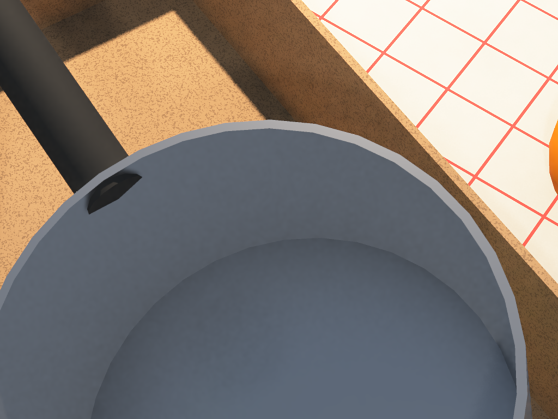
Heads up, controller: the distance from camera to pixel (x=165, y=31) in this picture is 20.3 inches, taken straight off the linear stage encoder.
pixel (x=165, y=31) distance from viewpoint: 20.3 inches
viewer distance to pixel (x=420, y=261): 14.8 inches
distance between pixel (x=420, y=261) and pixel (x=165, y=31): 6.9 inches
